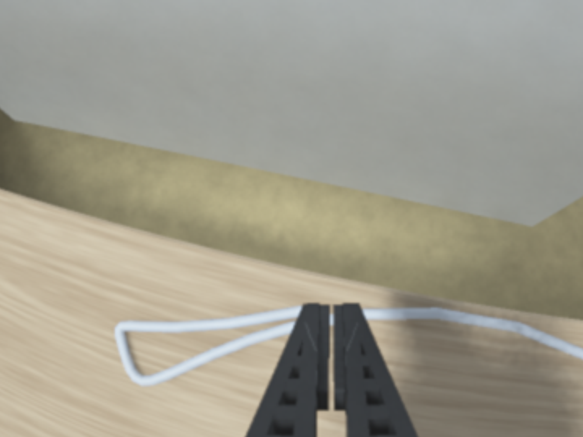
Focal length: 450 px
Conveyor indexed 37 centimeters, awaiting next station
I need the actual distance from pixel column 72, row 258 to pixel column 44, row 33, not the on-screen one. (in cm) About 56.7 centimeters
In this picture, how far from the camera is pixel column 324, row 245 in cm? About 94 centimeters
